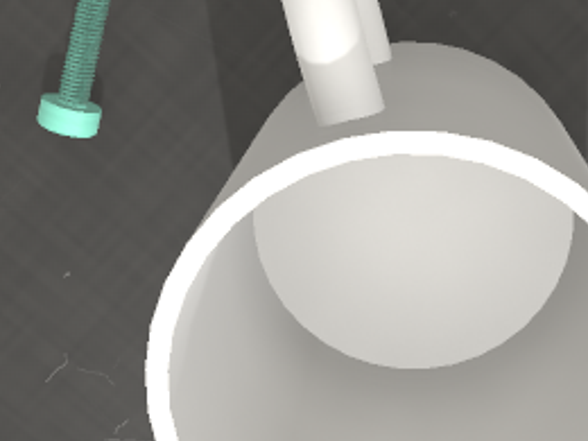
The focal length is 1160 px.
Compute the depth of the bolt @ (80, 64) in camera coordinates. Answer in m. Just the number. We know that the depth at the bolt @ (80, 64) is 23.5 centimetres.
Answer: 0.235
